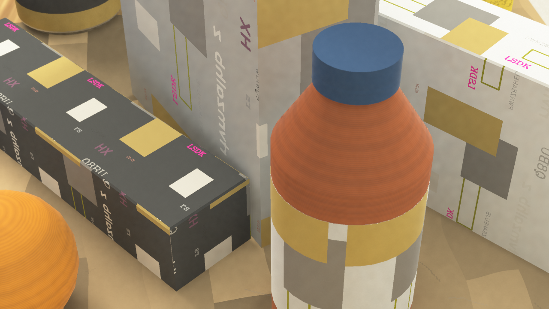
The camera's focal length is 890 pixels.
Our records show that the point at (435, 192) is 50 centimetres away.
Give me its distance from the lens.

50 centimetres

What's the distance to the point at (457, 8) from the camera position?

around 46.6 centimetres

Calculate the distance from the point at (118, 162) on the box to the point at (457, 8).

around 19.6 centimetres

